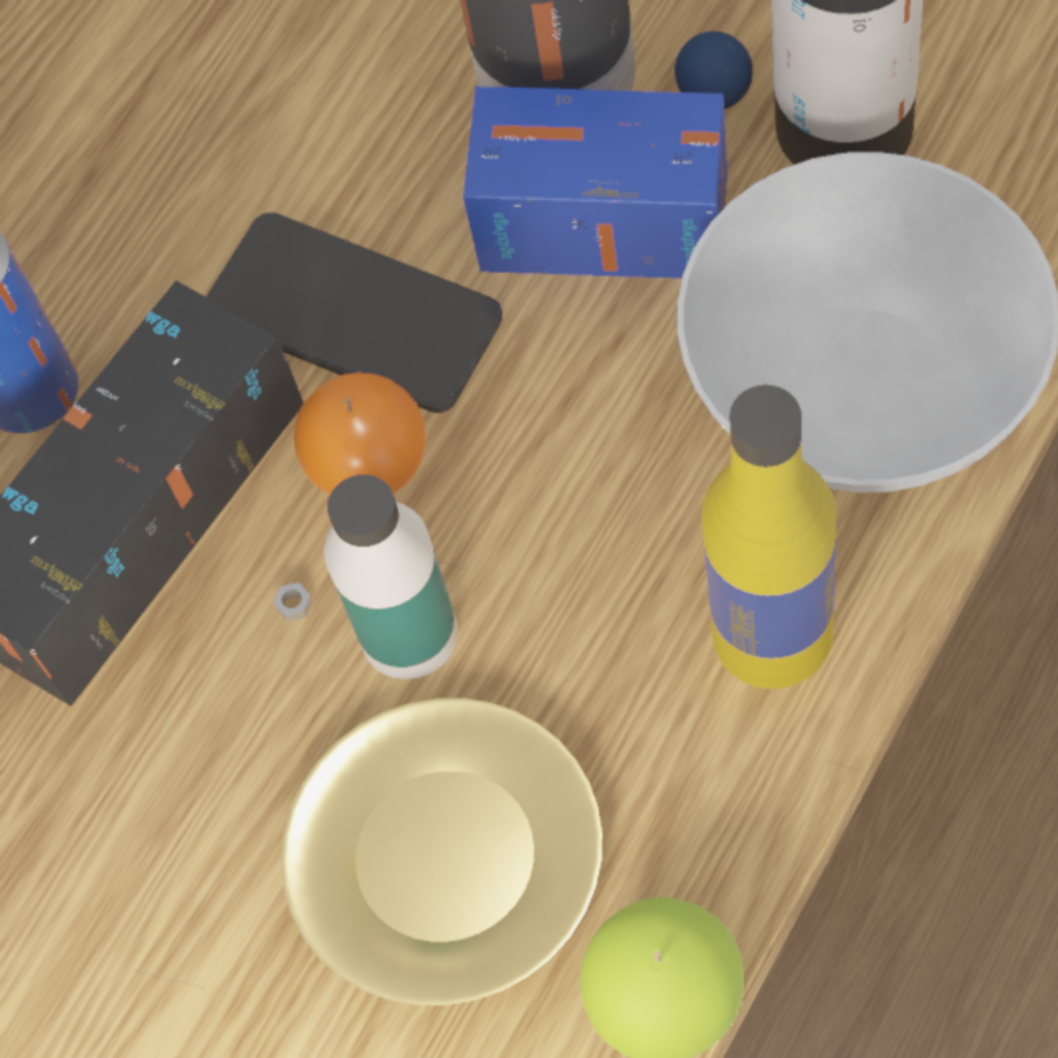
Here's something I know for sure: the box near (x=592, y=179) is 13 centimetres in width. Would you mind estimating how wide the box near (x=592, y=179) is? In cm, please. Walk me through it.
True size ≈ 13.0 cm (from the question)
Answer: 13.0 cm
